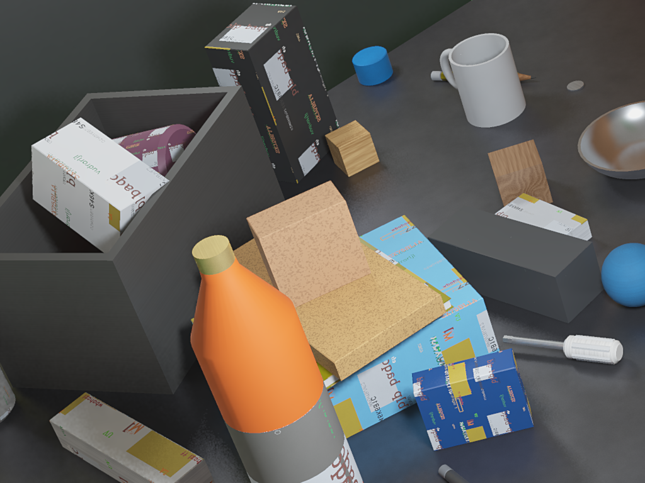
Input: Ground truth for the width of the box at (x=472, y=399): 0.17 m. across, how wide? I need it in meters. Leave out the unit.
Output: 0.17
